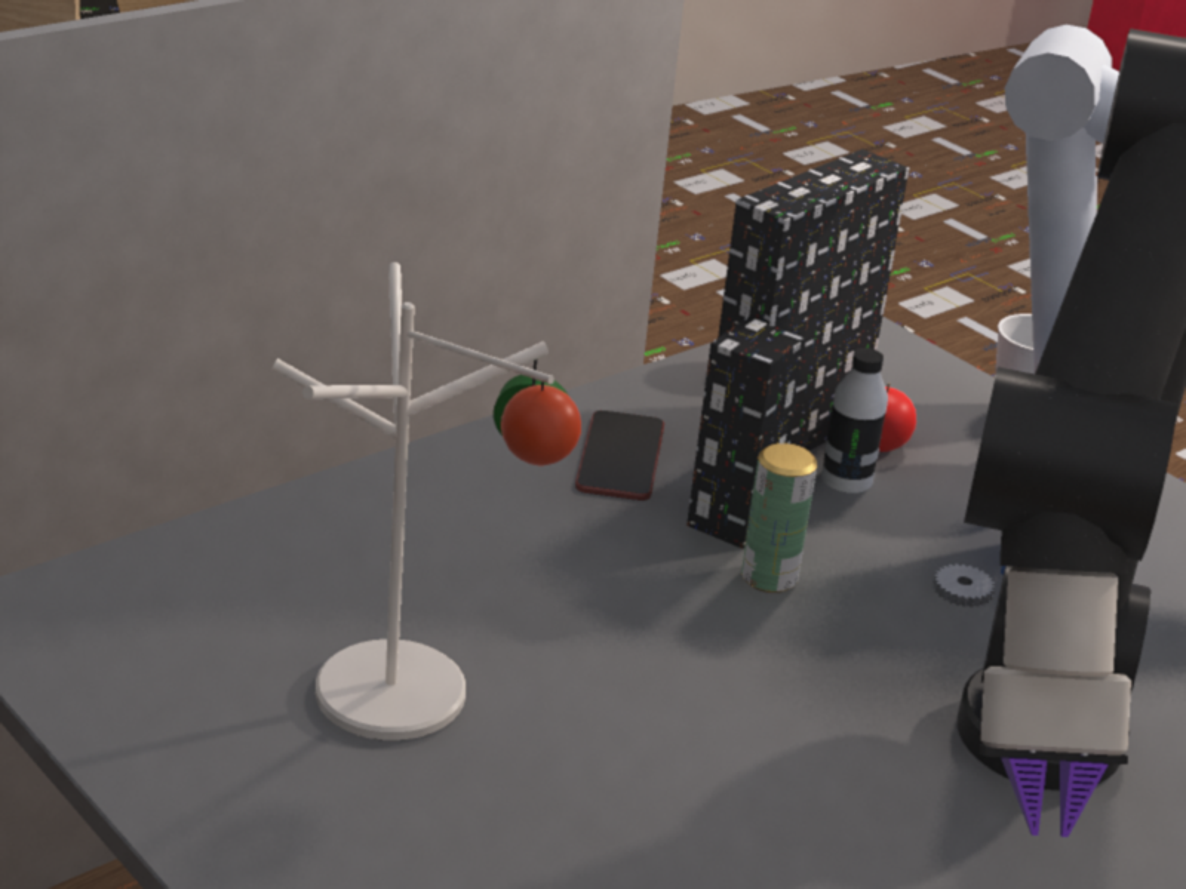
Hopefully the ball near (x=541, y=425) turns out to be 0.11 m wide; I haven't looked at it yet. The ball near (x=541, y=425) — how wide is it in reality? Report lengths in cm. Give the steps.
Depth ≈ 141.8 cm
Edges: (501, 425), (580, 425)
Apparent span = 580 - 501 = 79 px
Focal length ≈ 2030 px
Physical span = depth × apparent span / focal length = 141.8 × 79 / 2030 = 5.5 cm
